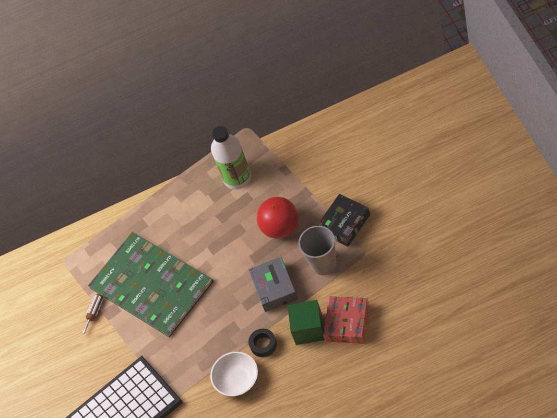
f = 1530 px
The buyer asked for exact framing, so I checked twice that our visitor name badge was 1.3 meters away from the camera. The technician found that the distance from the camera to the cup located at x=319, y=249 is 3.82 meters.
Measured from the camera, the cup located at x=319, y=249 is 3.82 meters away.
